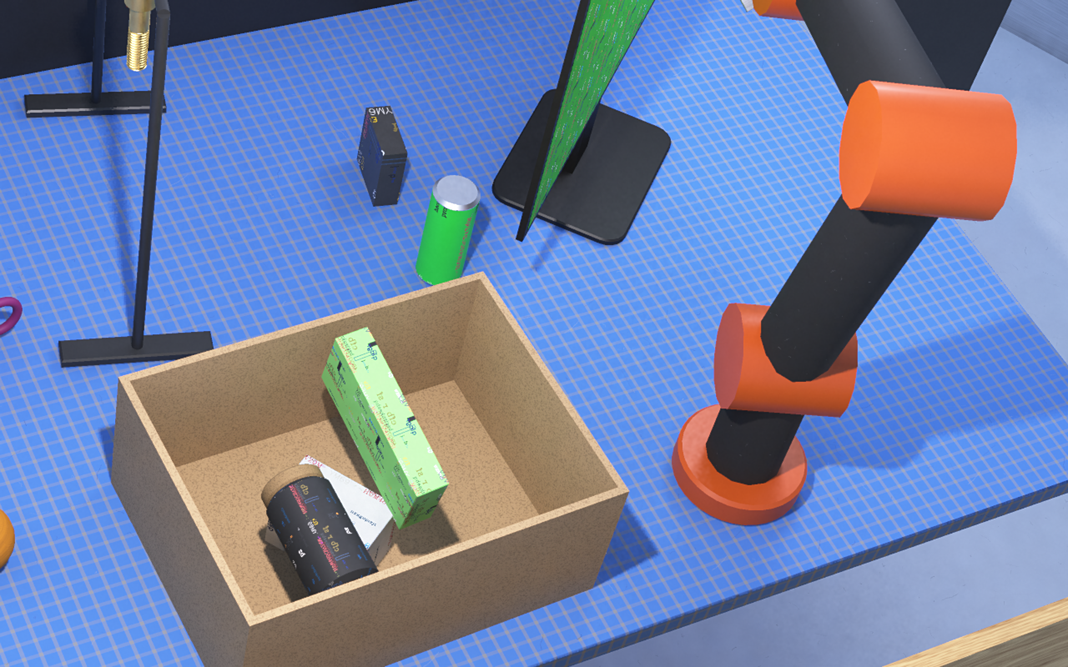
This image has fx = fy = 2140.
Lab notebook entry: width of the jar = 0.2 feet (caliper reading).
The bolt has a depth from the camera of 6.1 feet.
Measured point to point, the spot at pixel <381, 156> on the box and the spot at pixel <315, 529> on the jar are 1.7 feet apart.
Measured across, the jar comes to 0.2 feet.
